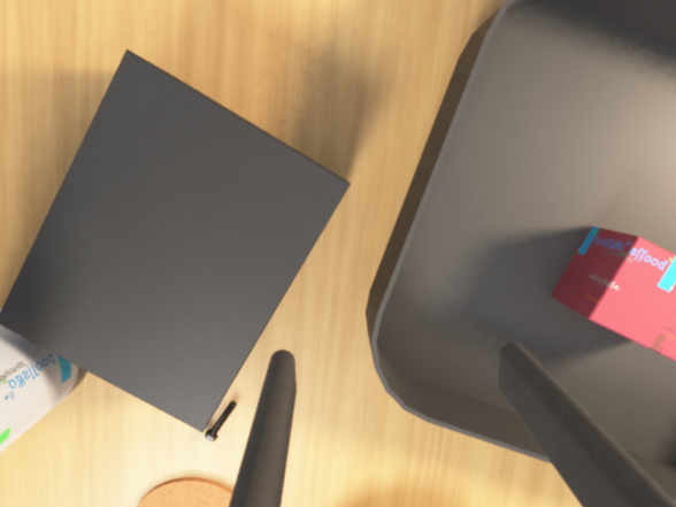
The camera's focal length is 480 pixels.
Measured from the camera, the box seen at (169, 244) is 23.1 cm away.
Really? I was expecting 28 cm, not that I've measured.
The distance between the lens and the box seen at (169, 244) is 23.1 cm.
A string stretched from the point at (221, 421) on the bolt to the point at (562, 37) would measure 31.3 cm.
